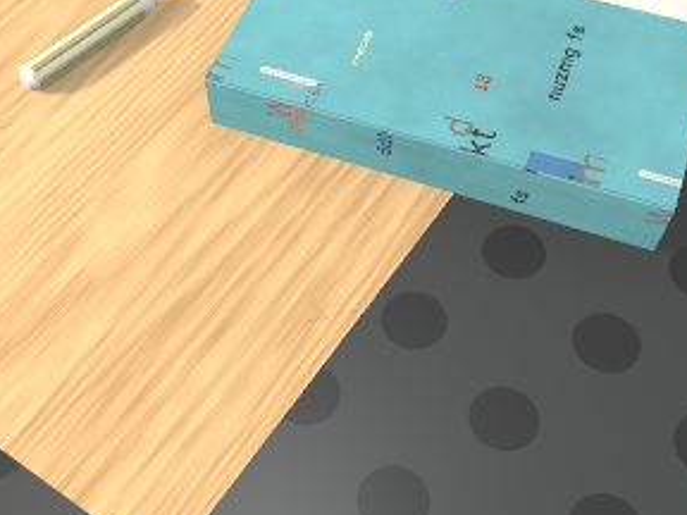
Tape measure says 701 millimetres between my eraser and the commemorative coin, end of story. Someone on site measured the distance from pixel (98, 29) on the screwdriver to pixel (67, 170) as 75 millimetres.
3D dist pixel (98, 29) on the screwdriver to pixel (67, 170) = 75 millimetres
